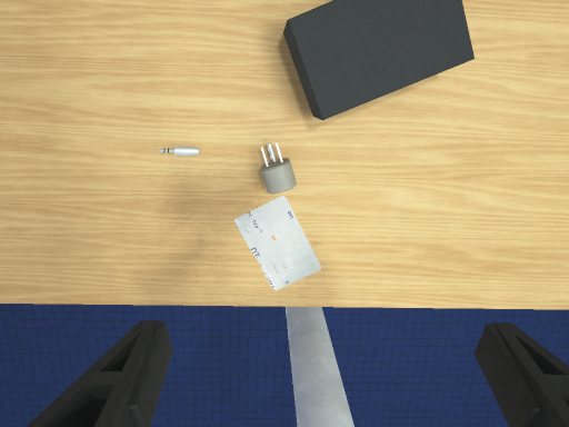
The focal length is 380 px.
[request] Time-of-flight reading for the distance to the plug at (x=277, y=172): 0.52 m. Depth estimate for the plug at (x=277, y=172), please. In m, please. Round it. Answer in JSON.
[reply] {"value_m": 0.52}
